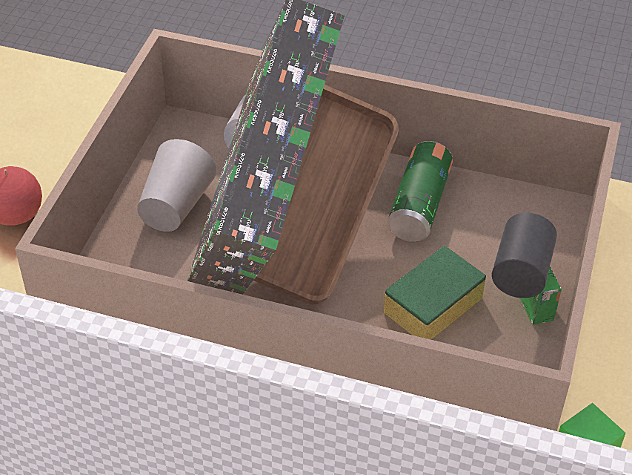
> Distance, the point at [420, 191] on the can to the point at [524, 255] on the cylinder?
About 0.2 metres, straight-line.
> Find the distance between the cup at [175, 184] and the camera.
It's 1.47 metres away.
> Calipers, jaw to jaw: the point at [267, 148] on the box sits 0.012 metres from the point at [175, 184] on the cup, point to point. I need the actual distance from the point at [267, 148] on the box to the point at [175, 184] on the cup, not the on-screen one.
That 0.012 metres doesn't fit this picture. I'd estimate 0.29 metres.
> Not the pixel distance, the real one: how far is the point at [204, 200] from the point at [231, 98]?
0.16 metres
